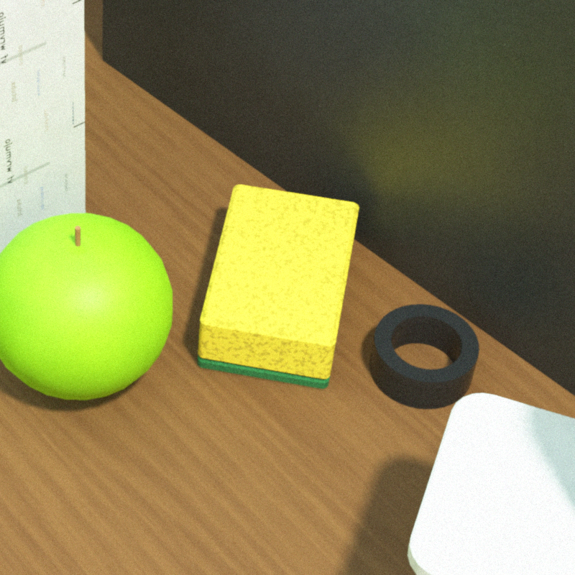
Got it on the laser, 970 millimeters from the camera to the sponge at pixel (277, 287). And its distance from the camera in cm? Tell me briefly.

It's 97 centimeters.

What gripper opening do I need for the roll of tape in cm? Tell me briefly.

6 centimeters wide.

